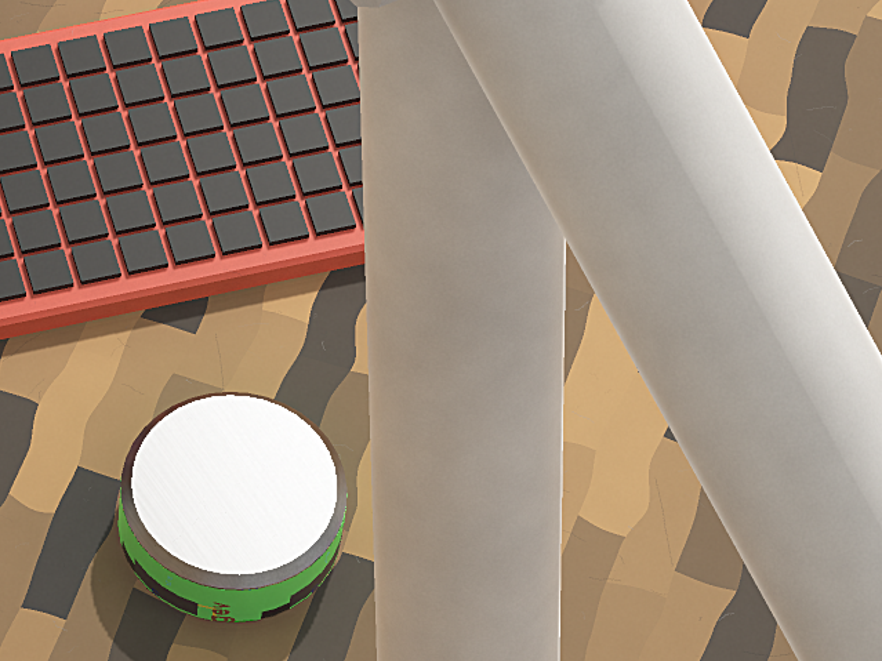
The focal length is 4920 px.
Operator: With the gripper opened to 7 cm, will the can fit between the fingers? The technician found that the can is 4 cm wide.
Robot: Yes.
